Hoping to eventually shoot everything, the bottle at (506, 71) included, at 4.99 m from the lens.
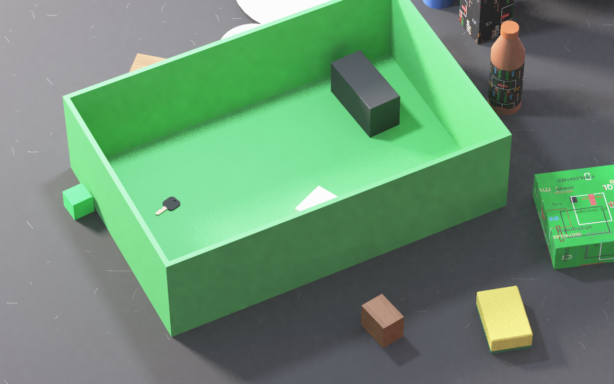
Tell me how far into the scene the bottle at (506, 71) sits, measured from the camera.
4.16 m
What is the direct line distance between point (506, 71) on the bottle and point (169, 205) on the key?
0.6 m
